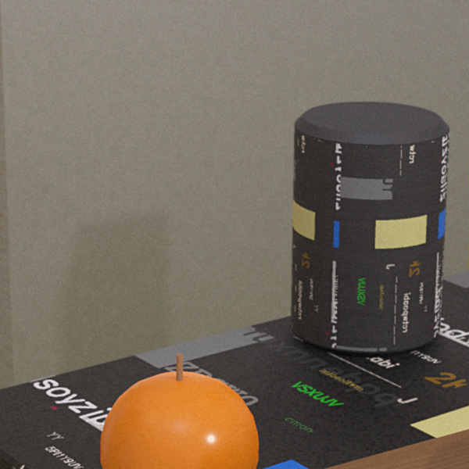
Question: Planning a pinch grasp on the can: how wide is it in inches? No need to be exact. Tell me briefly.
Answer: Approximately 3 inches.

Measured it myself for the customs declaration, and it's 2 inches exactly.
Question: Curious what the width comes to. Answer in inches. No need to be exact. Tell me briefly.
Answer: 2 inches

